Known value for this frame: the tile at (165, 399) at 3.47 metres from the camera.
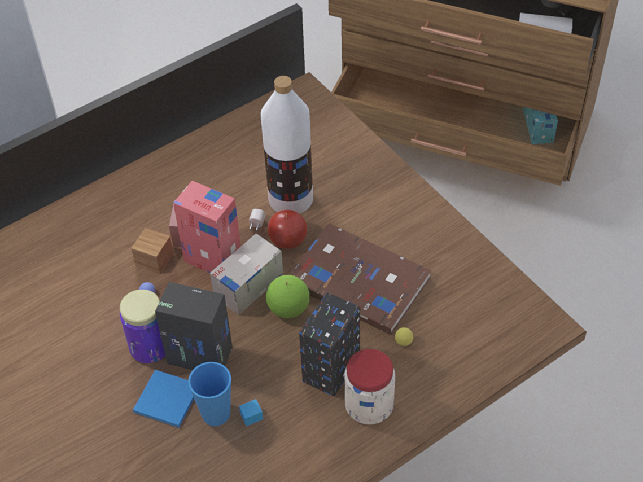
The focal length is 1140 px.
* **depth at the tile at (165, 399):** 3.47 metres
